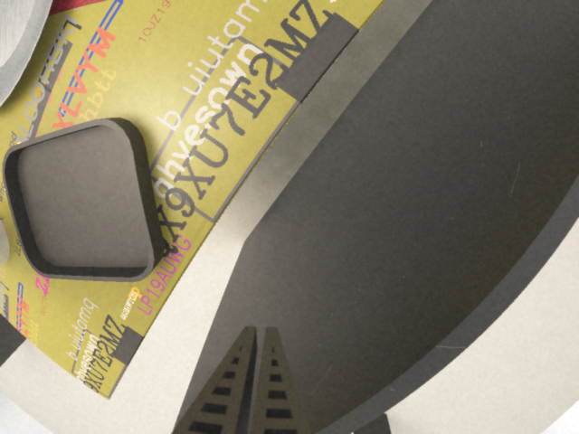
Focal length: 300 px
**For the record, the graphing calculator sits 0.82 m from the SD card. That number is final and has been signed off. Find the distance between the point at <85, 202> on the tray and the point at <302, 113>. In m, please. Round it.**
0.89

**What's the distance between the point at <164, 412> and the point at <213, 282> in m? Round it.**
1.27

